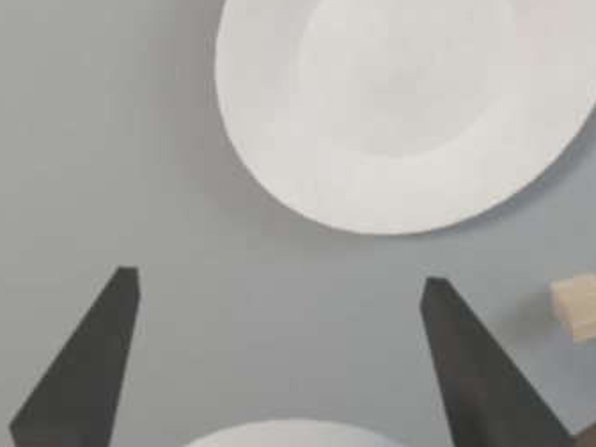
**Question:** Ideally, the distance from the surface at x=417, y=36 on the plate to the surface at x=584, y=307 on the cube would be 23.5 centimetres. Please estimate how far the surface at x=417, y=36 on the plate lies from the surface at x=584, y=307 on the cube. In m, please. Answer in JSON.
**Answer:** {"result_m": 0.208}

